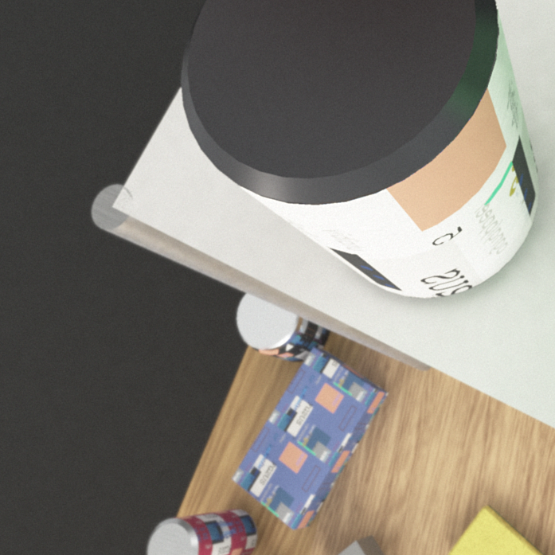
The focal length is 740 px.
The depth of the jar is 758mm.
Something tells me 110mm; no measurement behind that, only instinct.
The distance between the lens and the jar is 758mm.
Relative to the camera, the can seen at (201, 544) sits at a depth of 677mm.
